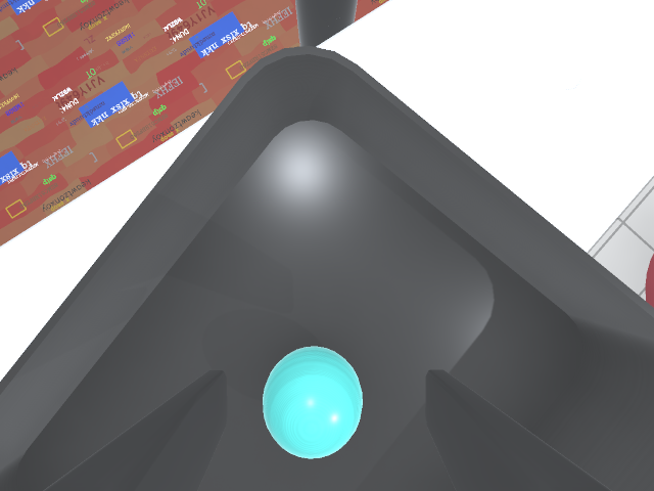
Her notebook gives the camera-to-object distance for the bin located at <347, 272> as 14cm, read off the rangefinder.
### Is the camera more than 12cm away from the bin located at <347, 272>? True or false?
true

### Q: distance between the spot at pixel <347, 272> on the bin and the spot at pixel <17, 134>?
126cm

